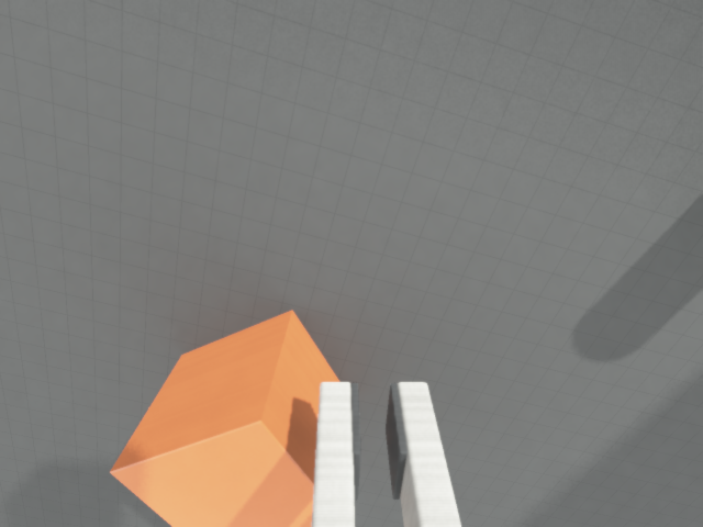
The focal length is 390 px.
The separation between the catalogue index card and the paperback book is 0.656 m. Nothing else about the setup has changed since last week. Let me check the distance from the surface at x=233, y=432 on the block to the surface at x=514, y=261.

0.103 m

